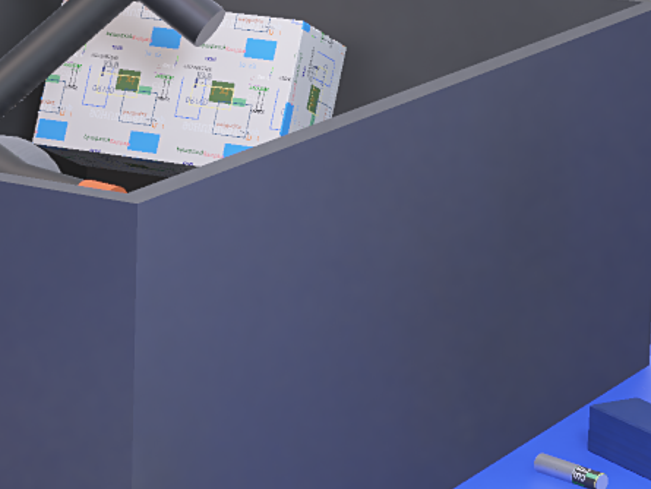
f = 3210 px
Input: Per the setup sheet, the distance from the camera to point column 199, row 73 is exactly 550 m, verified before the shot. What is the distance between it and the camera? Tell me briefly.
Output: About 1.9 m, going by the photo. Is 550 m a typo?
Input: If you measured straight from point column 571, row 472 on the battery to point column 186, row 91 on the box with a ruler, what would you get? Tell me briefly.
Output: Straight line: 0.37 m.
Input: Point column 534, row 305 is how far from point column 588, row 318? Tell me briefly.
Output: They're about 0.08 m apart.
